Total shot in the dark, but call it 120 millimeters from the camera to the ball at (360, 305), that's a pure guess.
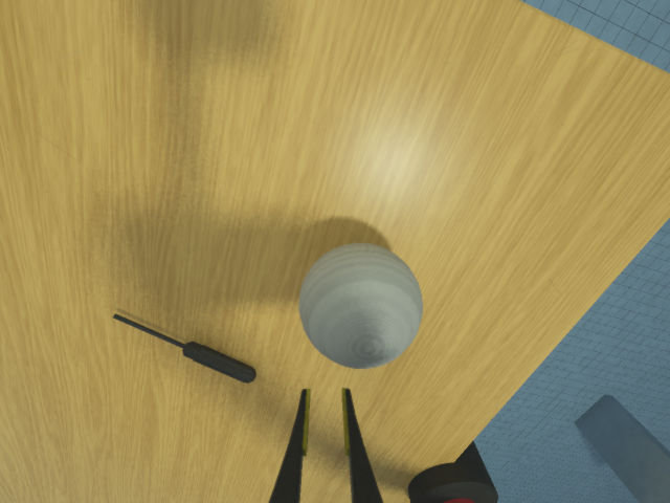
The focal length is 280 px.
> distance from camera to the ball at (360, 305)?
approximately 119 millimeters
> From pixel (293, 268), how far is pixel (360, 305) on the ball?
approximately 70 millimeters
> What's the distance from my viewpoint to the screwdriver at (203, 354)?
approximately 195 millimeters
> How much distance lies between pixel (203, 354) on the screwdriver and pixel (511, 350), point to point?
approximately 231 millimeters
